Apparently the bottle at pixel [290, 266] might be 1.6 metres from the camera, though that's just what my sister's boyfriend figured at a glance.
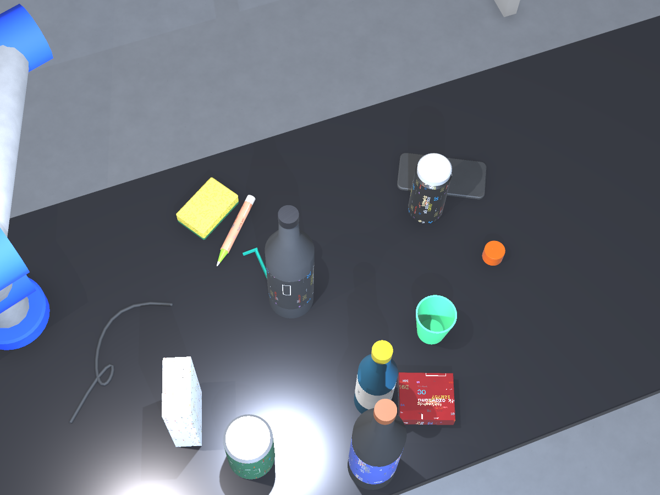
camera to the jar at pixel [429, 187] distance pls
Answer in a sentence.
It's roughly 1.61 metres from the lens.

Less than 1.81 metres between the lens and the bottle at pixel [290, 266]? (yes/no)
Yes.

